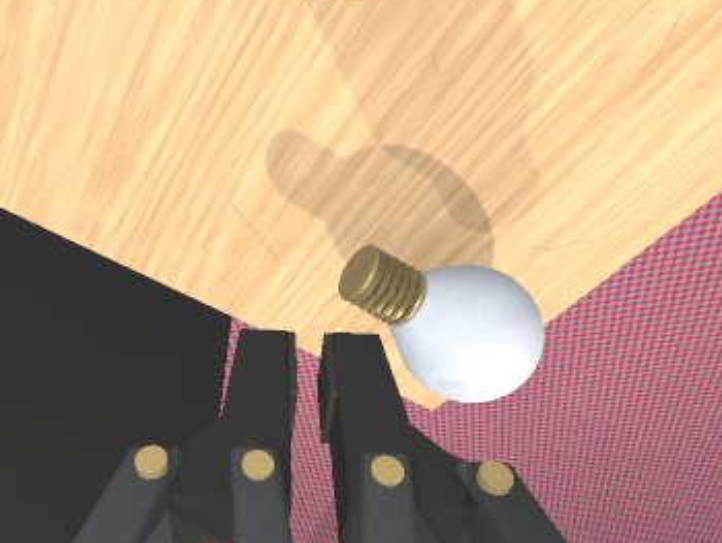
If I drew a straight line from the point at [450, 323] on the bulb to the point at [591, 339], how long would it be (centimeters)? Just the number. 139.9
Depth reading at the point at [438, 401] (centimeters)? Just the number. 32.8
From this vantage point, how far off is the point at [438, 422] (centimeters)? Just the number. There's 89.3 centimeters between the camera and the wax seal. 167.7
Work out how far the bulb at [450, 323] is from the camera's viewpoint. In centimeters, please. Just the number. 22.6
